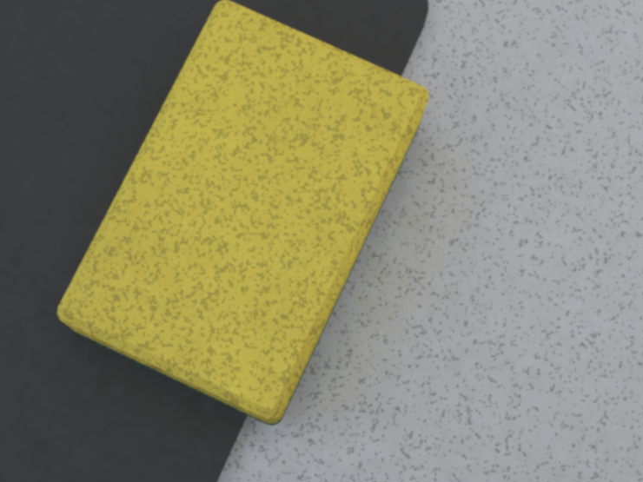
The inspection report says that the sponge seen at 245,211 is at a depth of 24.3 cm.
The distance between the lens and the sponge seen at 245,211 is 24.3 cm.
